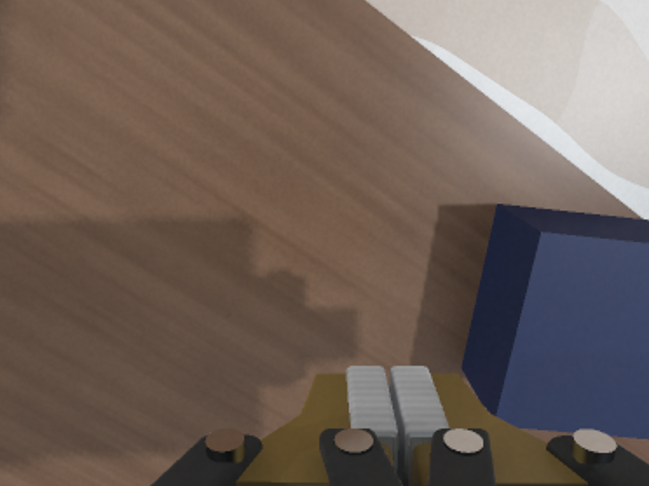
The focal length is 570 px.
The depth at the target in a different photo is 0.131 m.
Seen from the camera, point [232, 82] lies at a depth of 0.118 m.
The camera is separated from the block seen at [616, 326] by 0.111 m.
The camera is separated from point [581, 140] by 0.125 m.
